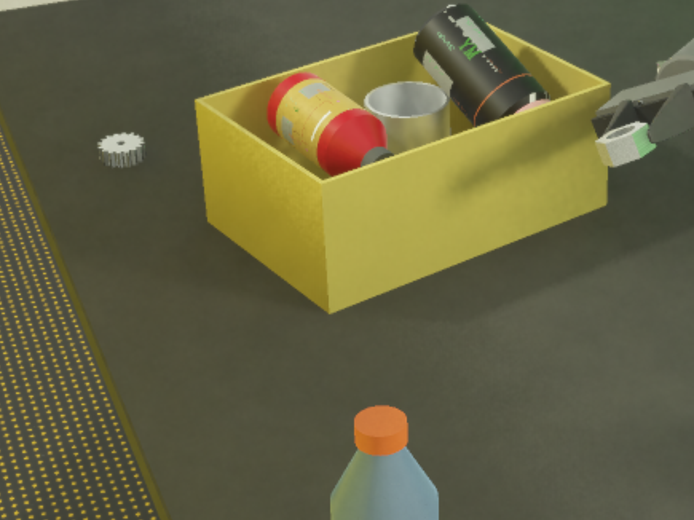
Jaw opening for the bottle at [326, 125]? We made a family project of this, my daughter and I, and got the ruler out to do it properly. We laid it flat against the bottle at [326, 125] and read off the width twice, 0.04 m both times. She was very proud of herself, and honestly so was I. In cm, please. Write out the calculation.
Real span = 4.0 cm, as given
No estimate is needed, so the answer is 4.0 cm.
